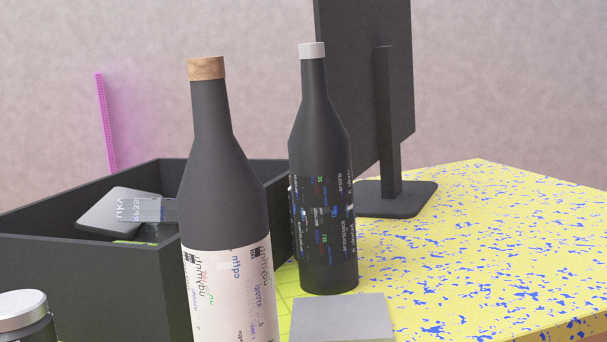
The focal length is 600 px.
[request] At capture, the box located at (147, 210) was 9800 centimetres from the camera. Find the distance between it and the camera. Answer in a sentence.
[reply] I think there's been a mix-up: it looks like 73.7 centimetres, not 9800 centimetres.
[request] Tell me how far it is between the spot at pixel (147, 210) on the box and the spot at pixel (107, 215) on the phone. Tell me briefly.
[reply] Straight line: 9.5 centimetres.
